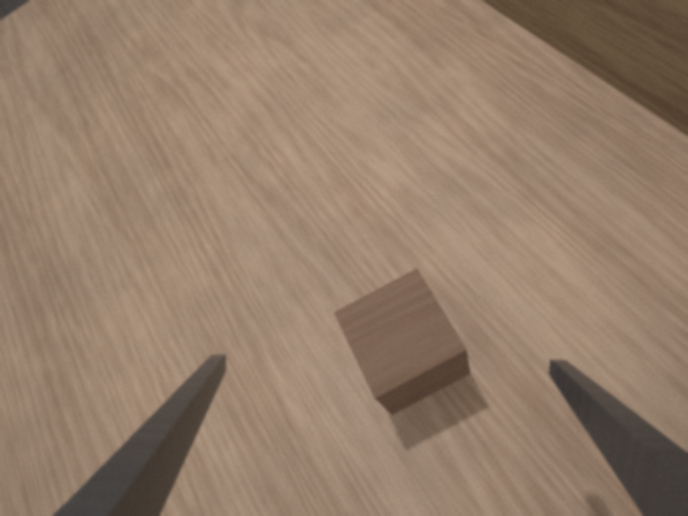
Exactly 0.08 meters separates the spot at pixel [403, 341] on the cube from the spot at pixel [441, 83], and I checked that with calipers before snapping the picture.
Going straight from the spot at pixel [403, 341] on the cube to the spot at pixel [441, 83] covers 0.08 meters.
